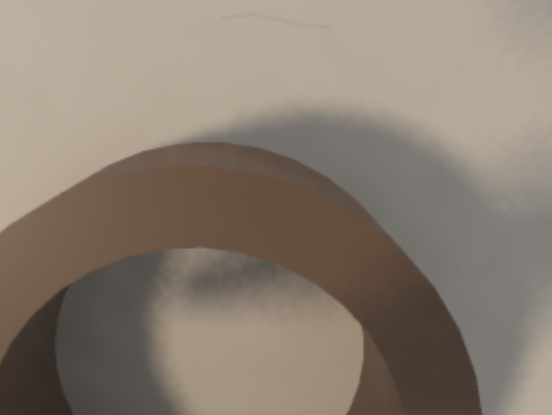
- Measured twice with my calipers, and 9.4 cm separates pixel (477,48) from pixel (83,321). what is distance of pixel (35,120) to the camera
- The depth is 13.4 cm.
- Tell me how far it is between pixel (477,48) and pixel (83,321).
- Straight line: 9.4 cm.
